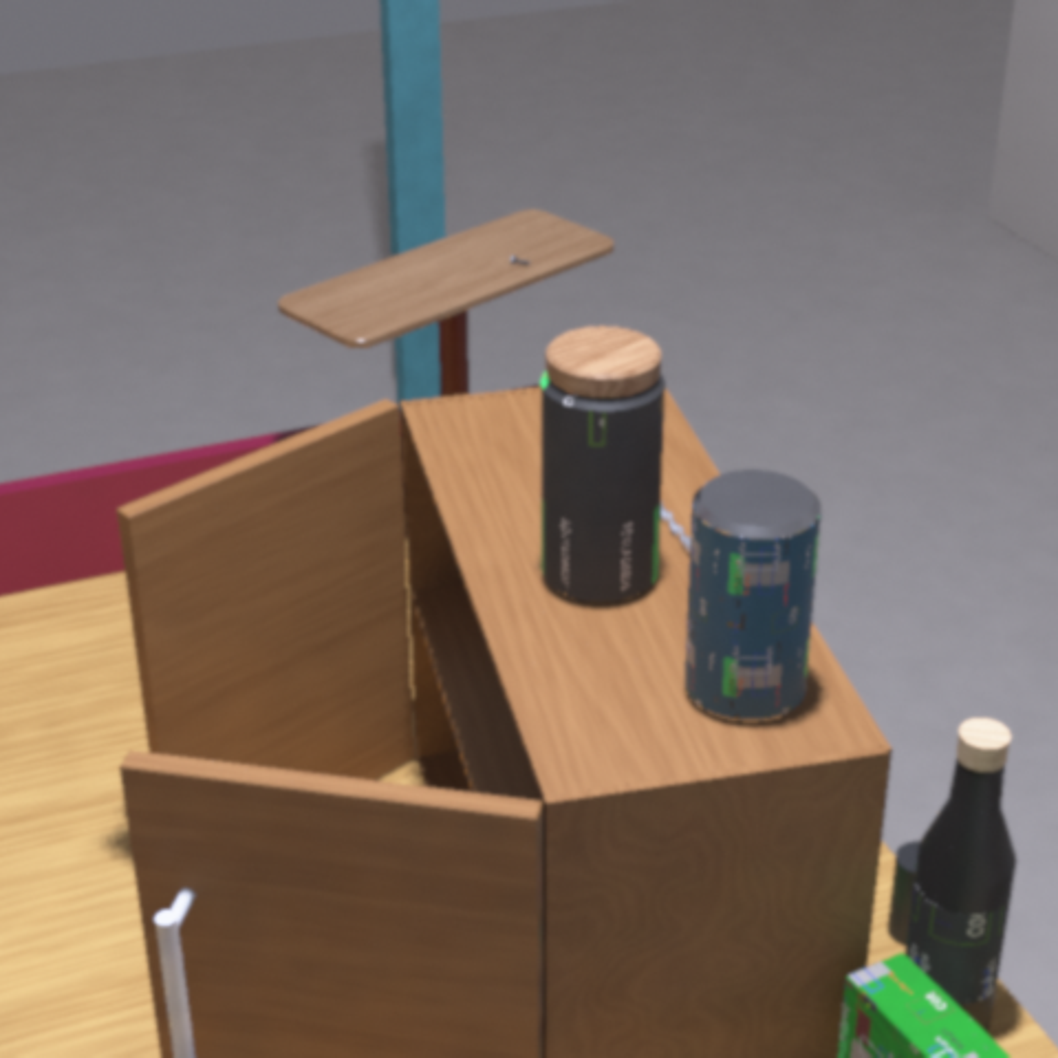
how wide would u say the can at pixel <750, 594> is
6.3cm

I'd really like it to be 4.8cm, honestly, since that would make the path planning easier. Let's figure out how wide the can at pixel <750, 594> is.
6.3cm

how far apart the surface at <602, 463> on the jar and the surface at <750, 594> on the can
13.5cm

